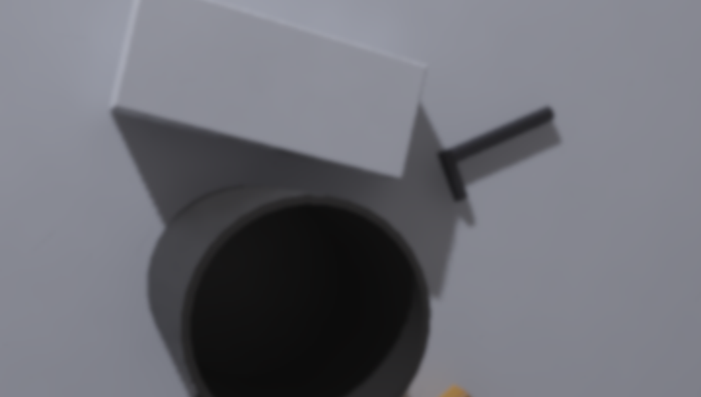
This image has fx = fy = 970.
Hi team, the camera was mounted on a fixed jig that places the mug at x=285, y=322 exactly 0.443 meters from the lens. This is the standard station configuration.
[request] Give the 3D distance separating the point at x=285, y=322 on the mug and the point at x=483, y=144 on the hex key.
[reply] 0.127 meters
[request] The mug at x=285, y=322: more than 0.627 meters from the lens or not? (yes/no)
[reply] No
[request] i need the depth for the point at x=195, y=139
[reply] 0.432 meters
